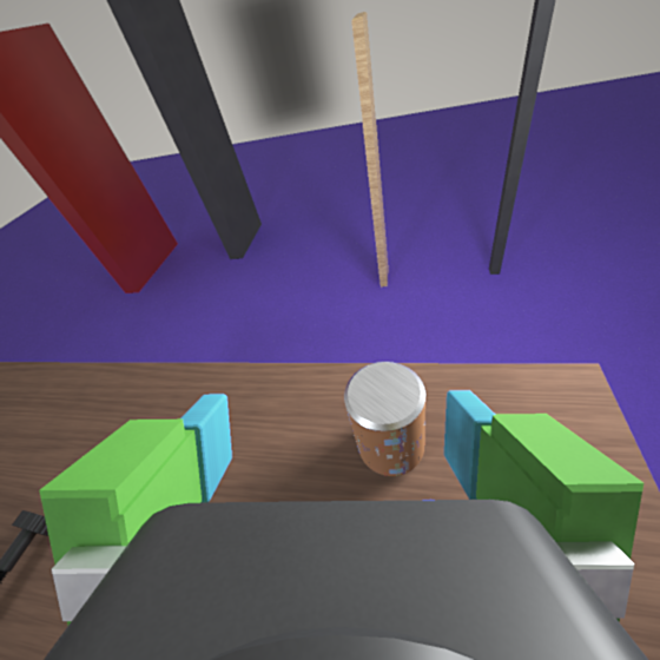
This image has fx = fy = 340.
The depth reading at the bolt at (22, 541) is 36.8 centimetres.
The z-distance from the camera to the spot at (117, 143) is 213.2 centimetres.
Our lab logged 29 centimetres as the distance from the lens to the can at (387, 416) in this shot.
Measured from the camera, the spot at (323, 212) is 254.8 centimetres away.
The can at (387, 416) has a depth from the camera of 29 centimetres.
